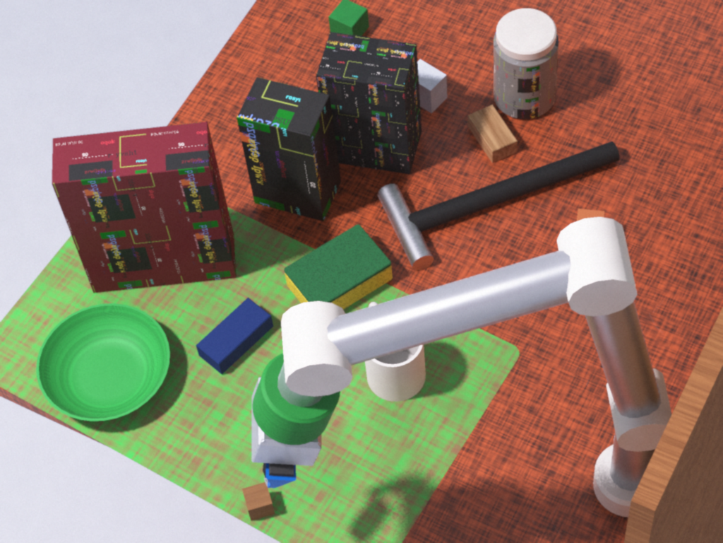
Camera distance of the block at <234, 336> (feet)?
6.1 ft, roughly.
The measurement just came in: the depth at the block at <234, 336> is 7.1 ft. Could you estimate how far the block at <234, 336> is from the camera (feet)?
7.1 ft.
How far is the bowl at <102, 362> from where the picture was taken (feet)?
It's 7.2 ft away.
